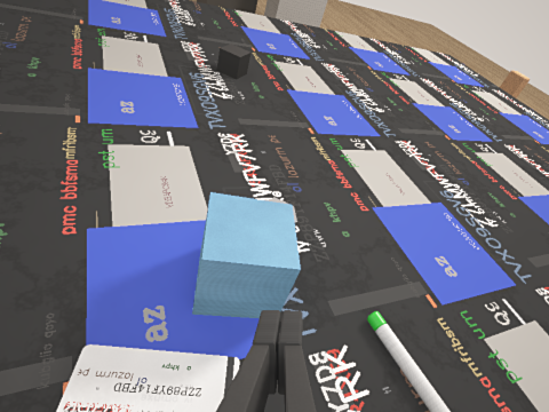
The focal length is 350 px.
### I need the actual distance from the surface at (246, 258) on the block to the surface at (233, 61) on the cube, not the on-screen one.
Around 376 mm.

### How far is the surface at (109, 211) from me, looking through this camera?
276 mm, roughly.

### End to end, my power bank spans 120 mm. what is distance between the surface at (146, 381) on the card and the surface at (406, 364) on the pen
Just about 160 mm.

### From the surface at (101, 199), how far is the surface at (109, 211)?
Straight line: 14 mm.

